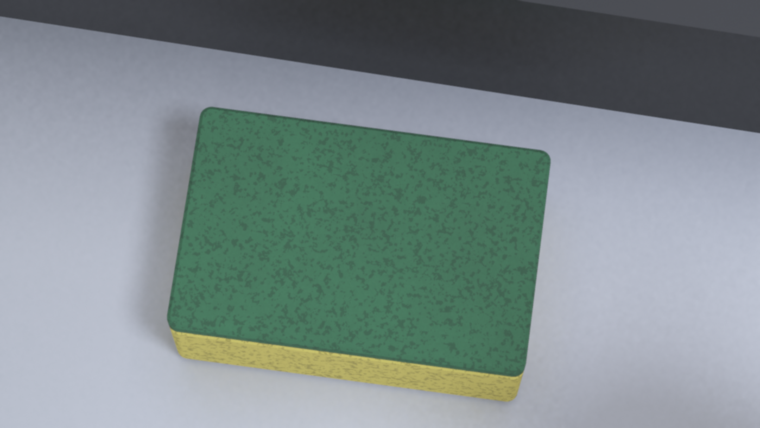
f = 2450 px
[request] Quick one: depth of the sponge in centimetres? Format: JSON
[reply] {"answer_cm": 64.8}
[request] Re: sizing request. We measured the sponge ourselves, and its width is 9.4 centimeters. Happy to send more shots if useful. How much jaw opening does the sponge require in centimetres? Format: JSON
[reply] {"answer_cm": 9.4}
